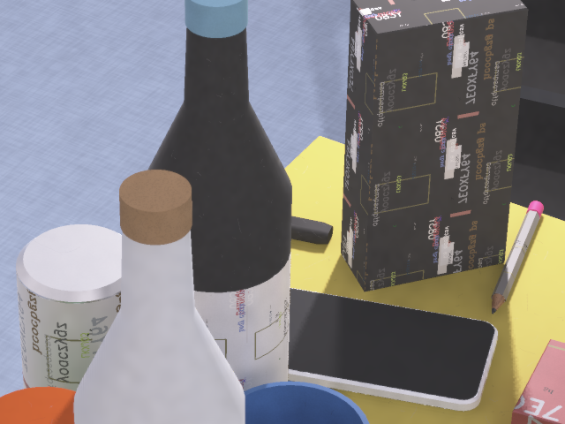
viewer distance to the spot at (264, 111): 2.83 m
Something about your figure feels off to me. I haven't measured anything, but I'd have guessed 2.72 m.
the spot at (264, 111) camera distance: 2.83 m
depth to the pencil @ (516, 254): 1.39 m
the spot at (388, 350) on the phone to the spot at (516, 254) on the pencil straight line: 0.12 m
